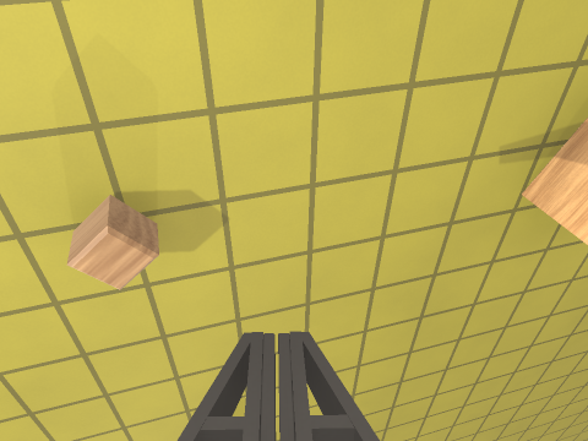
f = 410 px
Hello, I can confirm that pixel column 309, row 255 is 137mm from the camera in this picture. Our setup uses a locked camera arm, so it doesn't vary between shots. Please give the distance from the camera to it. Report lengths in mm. It's 137mm away.
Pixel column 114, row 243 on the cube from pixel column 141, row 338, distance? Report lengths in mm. 58mm
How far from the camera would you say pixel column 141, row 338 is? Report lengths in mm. That's 137mm.
